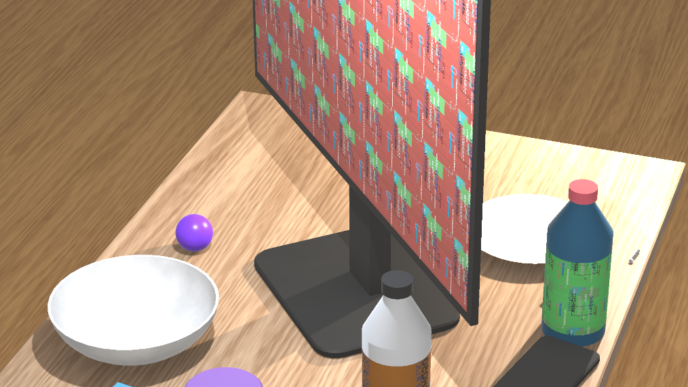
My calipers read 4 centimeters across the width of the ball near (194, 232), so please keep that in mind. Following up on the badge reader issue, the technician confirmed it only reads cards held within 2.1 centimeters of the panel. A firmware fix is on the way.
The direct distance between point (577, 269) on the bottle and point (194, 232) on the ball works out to 44 centimeters.
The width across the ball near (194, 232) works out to 4 centimeters.
